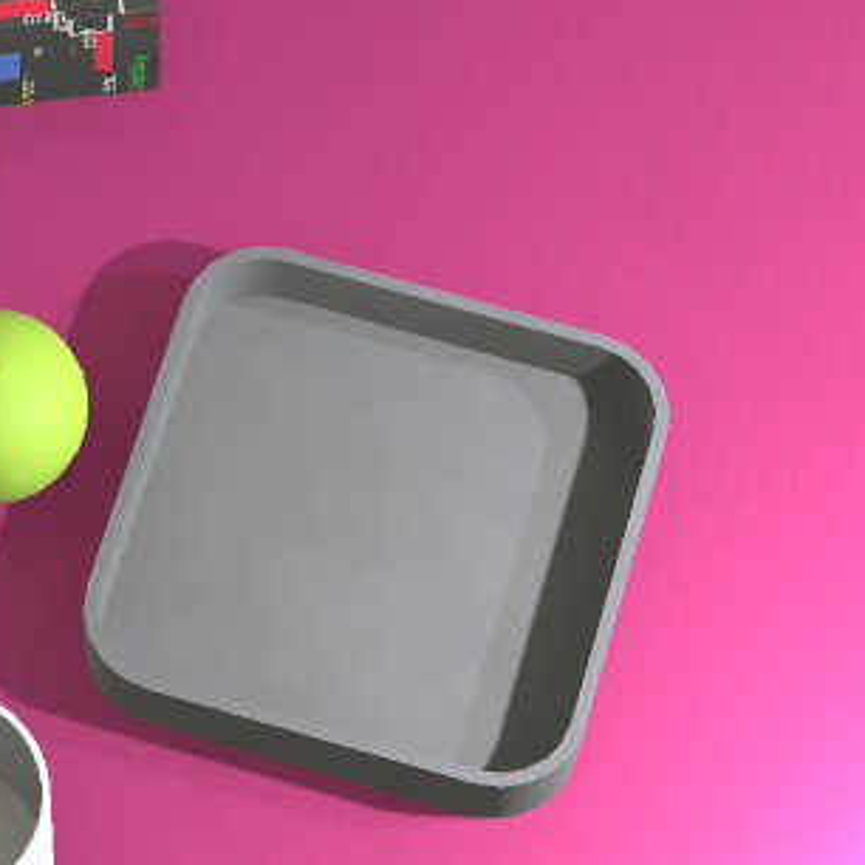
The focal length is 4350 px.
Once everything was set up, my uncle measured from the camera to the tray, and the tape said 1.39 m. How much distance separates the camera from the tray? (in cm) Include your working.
Distance: about 139.0 cm (your figure)
So the depth is 139.0 cm.
